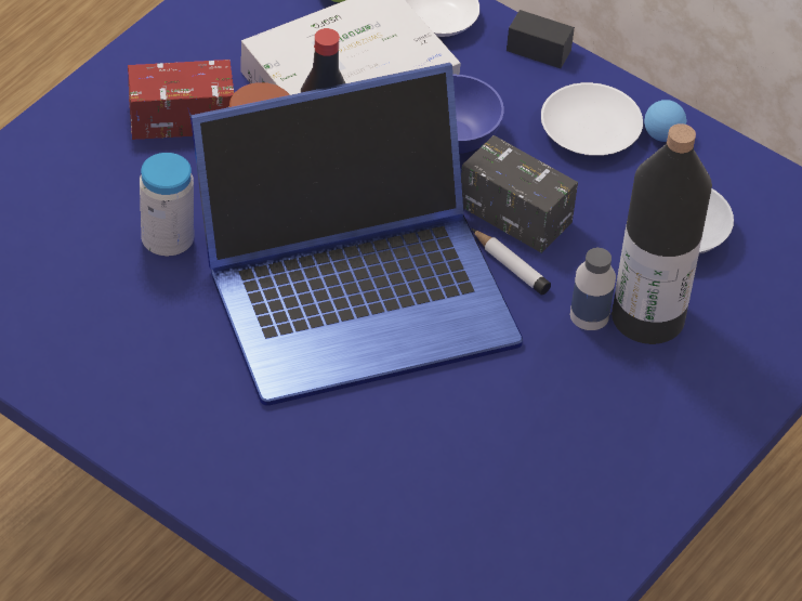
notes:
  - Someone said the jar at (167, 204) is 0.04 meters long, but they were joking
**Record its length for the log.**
roughly 0.13 meters

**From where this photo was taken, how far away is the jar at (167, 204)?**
roughly 3.15 meters

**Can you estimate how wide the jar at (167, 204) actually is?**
roughly 0.06 meters

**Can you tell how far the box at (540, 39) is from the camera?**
roughly 3.43 meters

